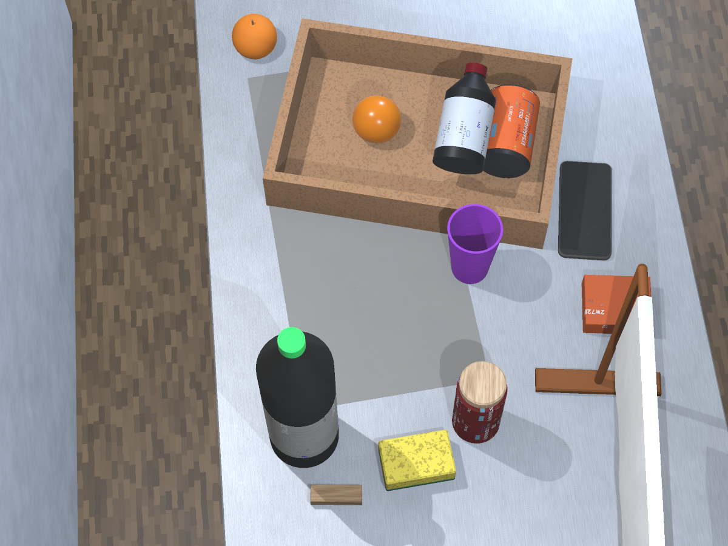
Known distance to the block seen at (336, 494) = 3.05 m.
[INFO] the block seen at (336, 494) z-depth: 3.05 m
